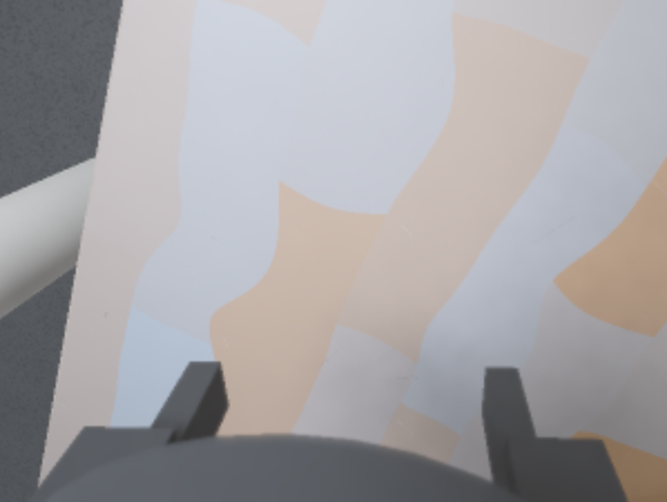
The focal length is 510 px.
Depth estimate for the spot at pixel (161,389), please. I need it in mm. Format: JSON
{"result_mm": 247}
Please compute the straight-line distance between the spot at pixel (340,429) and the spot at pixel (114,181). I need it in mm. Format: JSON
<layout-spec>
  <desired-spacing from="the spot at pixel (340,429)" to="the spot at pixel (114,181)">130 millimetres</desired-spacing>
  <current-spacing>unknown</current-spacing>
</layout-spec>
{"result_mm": 141}
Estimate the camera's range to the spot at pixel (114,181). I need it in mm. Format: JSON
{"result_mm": 204}
